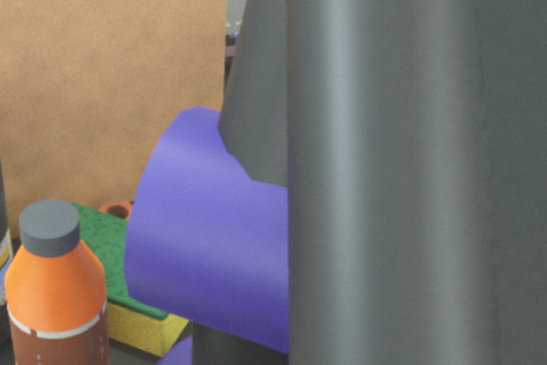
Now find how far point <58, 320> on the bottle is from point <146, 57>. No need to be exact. Approximately 21cm.
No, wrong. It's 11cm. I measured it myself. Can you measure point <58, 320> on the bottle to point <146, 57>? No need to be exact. 11cm.
